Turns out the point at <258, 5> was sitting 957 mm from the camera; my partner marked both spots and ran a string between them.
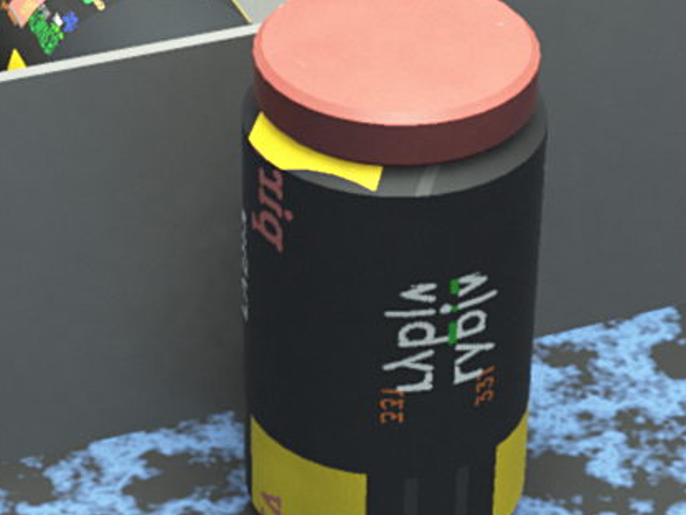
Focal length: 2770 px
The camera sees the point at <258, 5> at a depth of 957 mm.
